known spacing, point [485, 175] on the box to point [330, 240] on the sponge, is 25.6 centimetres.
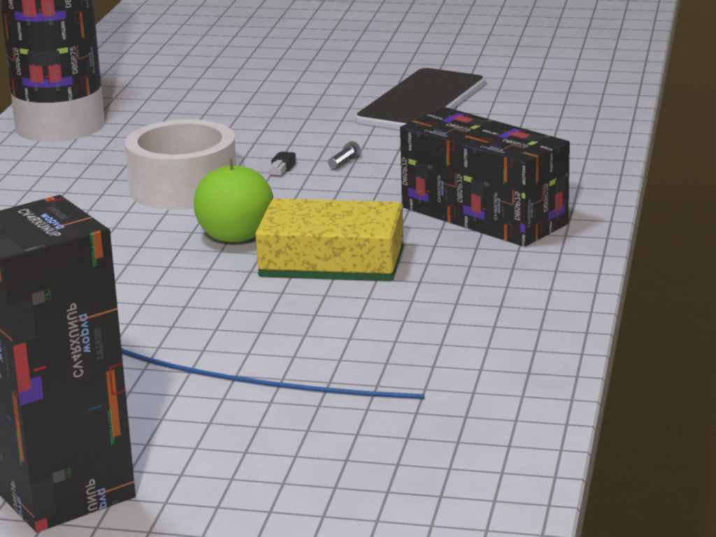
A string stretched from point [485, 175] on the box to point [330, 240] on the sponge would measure 25.6 centimetres.
